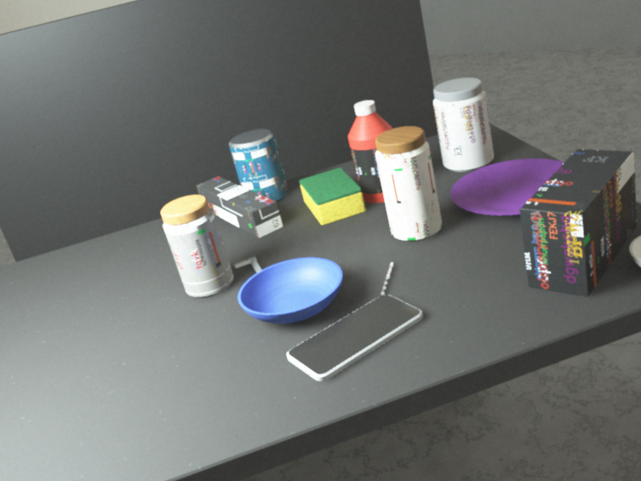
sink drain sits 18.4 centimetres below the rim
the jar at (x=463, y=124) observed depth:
111.5 centimetres
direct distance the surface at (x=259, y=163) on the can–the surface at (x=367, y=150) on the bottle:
18.9 centimetres
